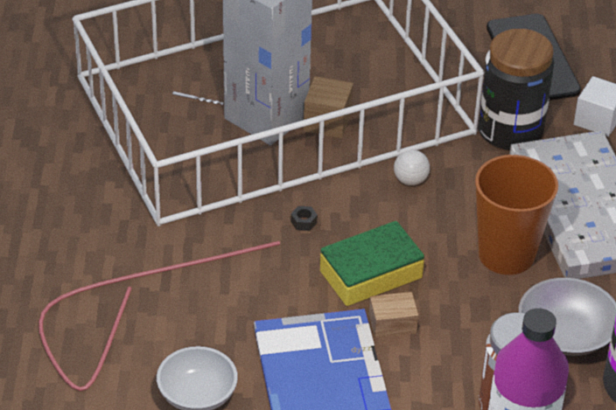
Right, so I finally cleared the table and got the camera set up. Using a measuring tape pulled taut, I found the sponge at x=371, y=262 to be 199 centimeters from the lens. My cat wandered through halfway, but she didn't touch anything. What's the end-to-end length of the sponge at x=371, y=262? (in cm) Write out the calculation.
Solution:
Depth = 199.0 cm (your figure)
Opposite edges: (327, 279), (416, 246)
Apparent size = sqrt((416 - 327)**2 + (279 - 246)**2) = 95 px
Focal length ~ 1860 px
Actual size = depth * apparent size / focal length = 199.0 * 95 / 1860 = 10.2 cm
